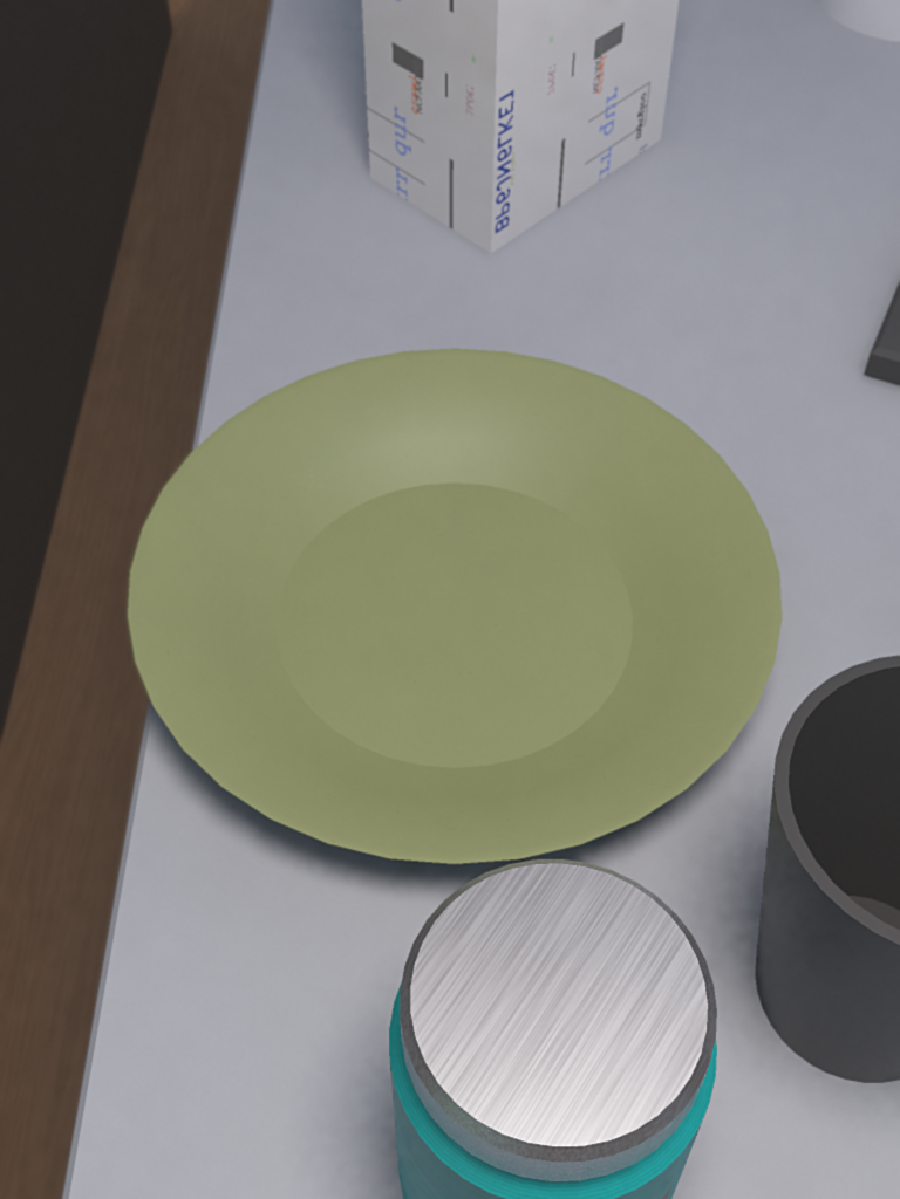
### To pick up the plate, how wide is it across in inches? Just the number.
7.3

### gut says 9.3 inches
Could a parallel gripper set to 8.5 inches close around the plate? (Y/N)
Y.

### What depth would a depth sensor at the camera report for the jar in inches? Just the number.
10.7

